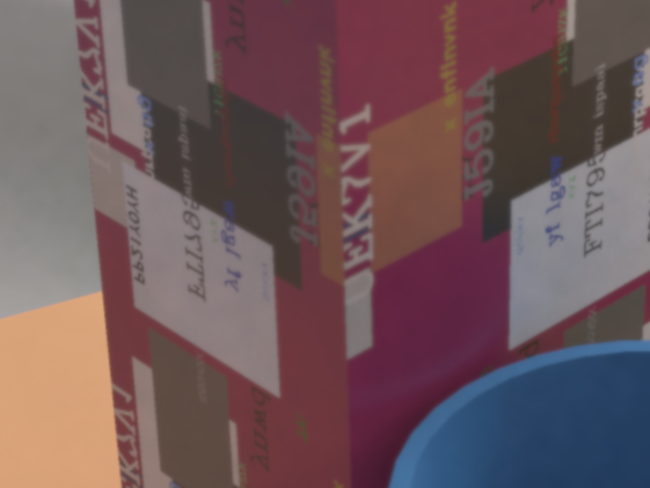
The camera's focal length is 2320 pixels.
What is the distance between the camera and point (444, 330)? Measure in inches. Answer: 13.9
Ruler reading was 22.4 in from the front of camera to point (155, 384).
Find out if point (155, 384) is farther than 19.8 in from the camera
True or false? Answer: True.
